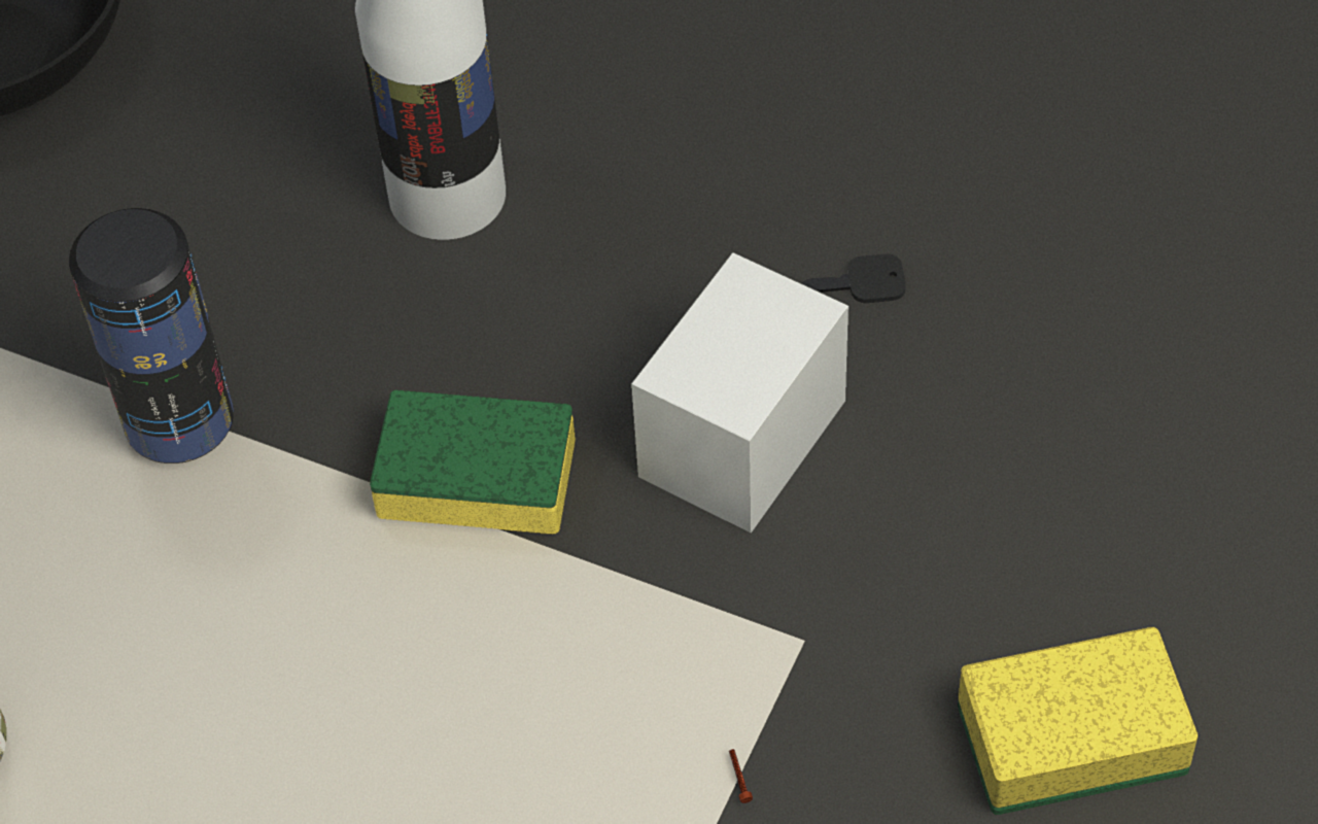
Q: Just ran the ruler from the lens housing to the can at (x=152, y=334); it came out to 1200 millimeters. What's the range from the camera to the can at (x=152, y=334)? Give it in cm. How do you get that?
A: Depth ≈ 120.0 cm, as given
There's nothing to calculate: the depth is 120.0 cm.
